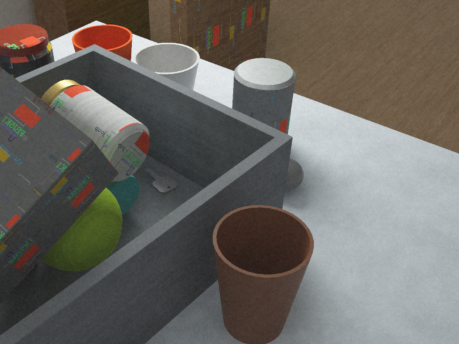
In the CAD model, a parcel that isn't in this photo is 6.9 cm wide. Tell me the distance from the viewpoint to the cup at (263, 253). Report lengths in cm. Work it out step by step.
True span ≈ 7.4 cm
Edge pixels: (215, 257), (298, 289)
Apparent span = √((298 − 215)² + (289 − 257)²) = 89 px
Focal length ≈ 550 px
Distance = focal length × true span / apparent span = 550 × 7.4 / 89 = 45.7 cm
